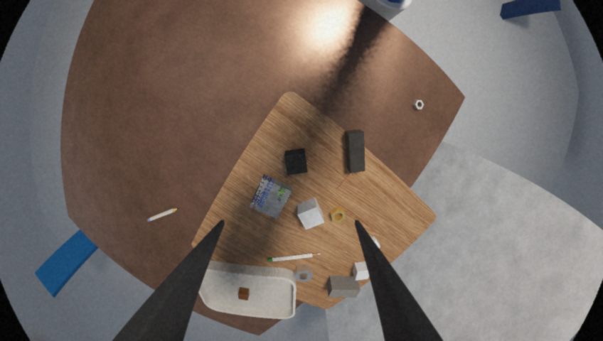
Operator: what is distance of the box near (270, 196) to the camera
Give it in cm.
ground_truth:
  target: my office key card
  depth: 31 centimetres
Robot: approximately 34 centimetres
